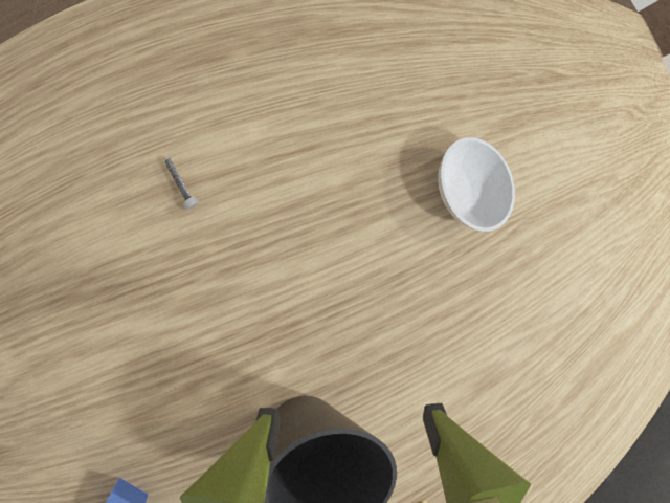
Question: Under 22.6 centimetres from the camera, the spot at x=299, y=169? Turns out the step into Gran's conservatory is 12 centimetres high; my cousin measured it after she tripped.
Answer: no

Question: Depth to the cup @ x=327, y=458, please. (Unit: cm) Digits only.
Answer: 24.7

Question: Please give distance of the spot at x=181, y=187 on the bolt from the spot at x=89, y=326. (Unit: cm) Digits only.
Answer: 13.3

